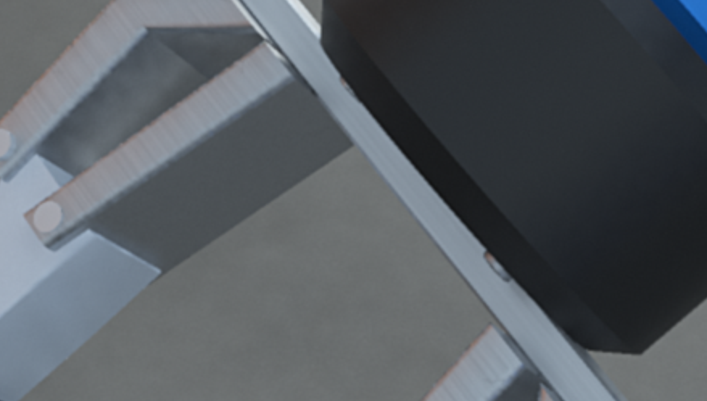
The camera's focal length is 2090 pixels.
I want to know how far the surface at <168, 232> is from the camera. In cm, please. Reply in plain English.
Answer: The distance between the lens and the surface at <168, 232> is 30.7 cm.
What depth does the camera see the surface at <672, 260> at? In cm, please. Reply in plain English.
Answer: The camera is separated from the surface at <672, 260> by 26.3 cm.
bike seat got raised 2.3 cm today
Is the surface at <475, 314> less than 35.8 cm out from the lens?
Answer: no
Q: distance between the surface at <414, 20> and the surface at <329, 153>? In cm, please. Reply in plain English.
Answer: A string stretched from the surface at <414, 20> to the surface at <329, 153> would measure 5.2 cm.
